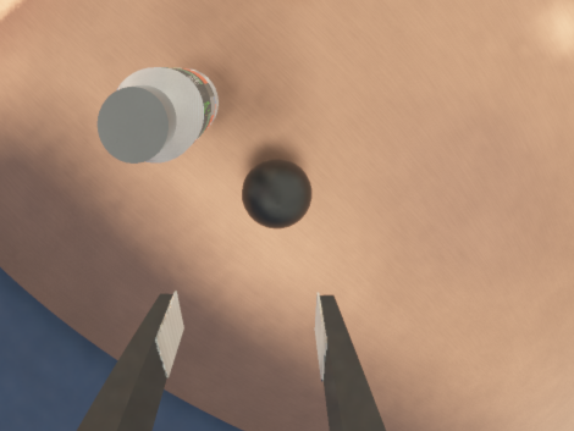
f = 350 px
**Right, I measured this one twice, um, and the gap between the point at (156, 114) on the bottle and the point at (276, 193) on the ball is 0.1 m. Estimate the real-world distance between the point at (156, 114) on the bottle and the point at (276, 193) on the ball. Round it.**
0.1 m.

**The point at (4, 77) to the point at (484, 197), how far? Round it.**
About 0.43 m.

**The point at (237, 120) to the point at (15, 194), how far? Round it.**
About 0.22 m.

